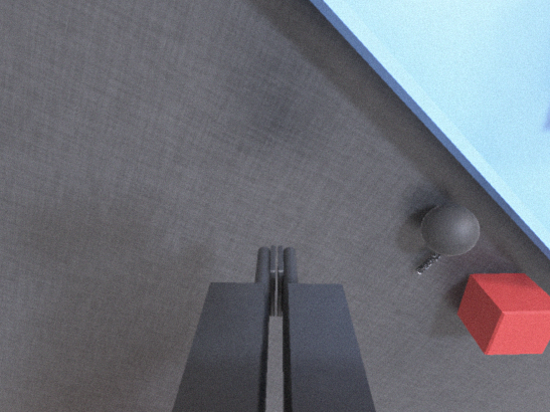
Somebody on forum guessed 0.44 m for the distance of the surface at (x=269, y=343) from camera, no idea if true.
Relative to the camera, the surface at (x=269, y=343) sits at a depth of 0.261 m.
